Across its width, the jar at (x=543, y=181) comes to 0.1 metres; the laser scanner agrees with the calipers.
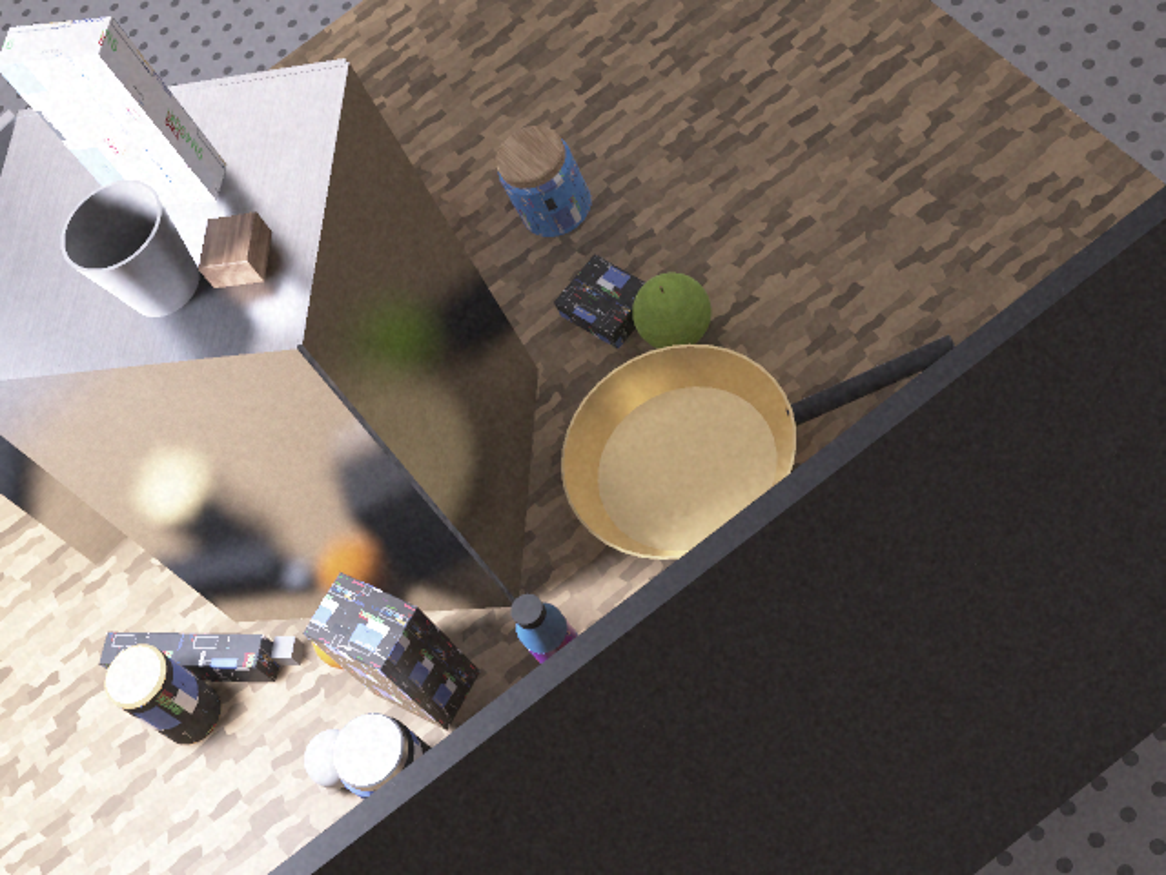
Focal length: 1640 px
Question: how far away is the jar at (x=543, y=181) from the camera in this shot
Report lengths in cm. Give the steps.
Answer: Physical size = 10.0 cm (as stated)
Edge pixels: (511, 197), (576, 164)
Size in pixels = √((576 − 511)² + (197 − 164)²) = 73 px
Distance = focal length × physical size ÷ size in pixels = 1640 × 10.0 ÷ 73 = 224.7 cm
